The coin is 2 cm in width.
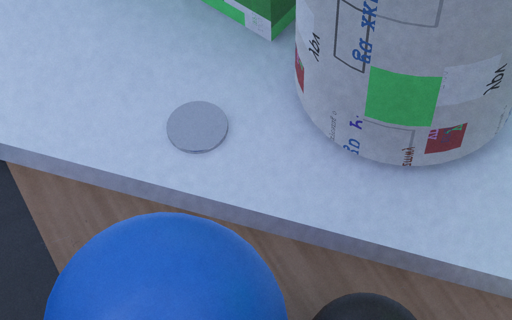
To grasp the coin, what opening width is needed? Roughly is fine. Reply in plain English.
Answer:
2 cm wide.
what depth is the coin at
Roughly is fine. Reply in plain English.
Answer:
29 cm from the camera.
